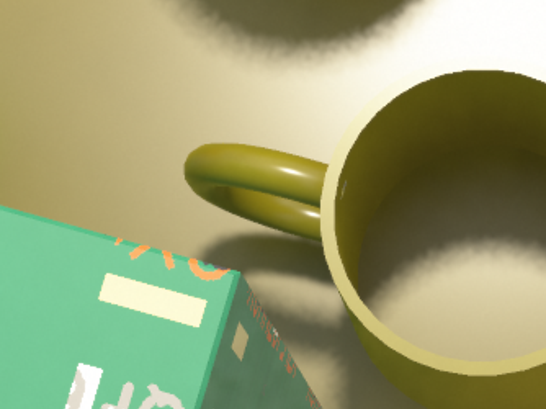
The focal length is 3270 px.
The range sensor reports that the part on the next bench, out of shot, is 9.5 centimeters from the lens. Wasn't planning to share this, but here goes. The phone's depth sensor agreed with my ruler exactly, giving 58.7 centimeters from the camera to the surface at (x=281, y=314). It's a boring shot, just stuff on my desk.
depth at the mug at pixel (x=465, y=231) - 58.4 centimeters
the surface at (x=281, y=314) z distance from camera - 58.7 centimeters
